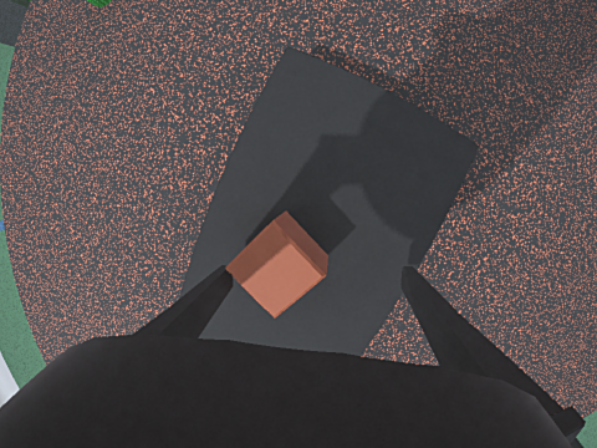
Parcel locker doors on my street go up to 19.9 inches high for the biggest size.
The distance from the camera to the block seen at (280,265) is 4.2 inches.
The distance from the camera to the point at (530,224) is 5.6 inches.
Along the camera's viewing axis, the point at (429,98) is 5.5 inches out.
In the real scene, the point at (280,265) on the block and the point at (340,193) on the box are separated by 1.8 inches, point to point.
